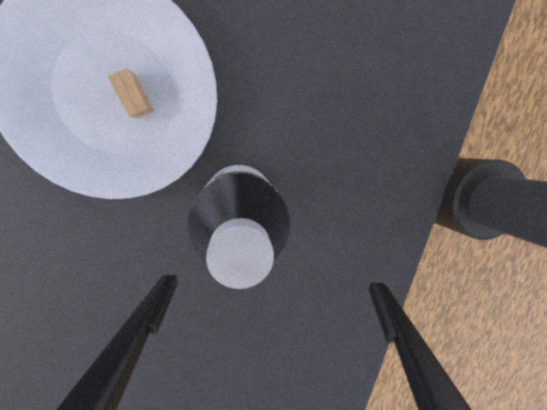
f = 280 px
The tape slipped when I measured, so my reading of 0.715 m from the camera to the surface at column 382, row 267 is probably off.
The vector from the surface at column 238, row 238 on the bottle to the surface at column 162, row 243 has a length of 0.196 m.
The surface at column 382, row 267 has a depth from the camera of 0.329 m.
